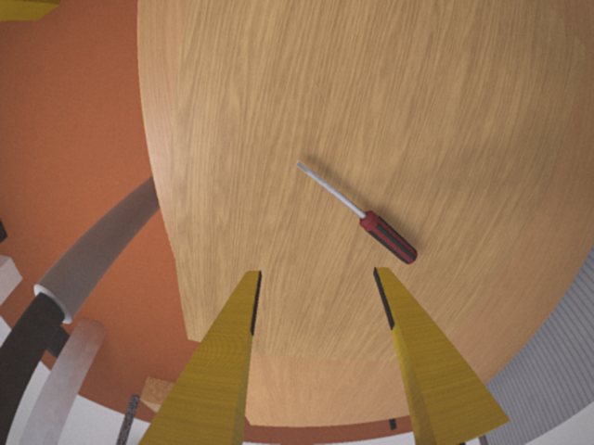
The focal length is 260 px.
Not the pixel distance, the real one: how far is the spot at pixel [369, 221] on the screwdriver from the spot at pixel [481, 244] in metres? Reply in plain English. 0.147 m or so.
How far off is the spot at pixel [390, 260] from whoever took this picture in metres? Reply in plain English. That's 0.231 m.
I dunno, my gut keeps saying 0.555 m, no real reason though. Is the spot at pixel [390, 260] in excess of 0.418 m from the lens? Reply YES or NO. NO
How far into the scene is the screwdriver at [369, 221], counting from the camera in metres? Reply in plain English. I'd estimate 0.192 m.
